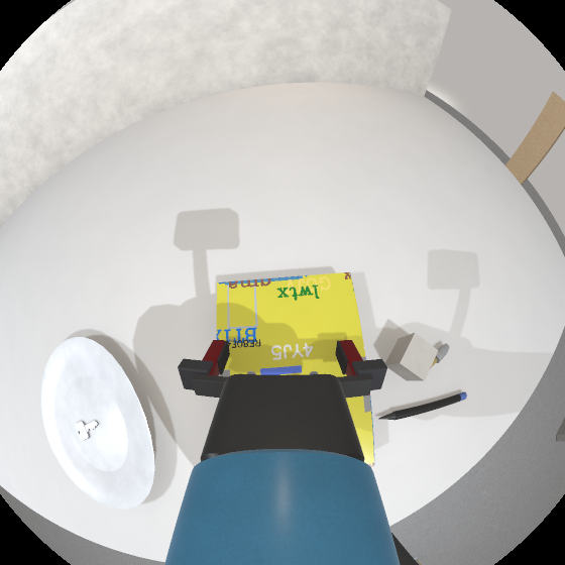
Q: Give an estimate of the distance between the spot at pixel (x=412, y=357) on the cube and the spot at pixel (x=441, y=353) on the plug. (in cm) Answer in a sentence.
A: I get 5.7 cm.
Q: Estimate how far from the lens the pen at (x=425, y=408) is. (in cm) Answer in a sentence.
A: I'd estimate 16.1 cm.
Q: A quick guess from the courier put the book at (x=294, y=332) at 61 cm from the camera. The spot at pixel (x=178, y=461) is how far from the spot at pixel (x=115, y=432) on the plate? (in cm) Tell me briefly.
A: roughly 8 cm
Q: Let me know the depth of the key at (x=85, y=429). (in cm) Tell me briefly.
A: About 14.2 cm from the camera.
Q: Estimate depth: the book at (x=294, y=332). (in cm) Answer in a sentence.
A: It's roughly 17.4 cm from the lens.
